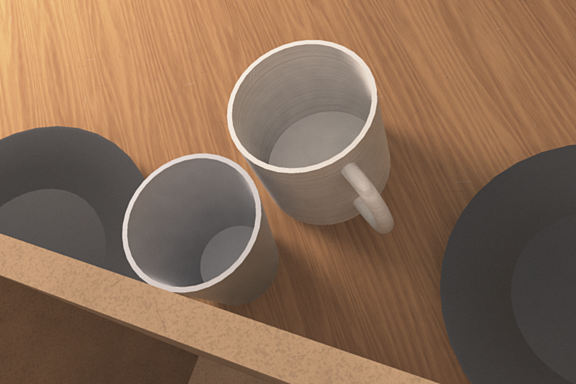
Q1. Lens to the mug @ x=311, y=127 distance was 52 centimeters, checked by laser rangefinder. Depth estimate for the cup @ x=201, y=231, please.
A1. 48.7 centimeters

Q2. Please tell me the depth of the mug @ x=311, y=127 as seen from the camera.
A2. 52 centimeters

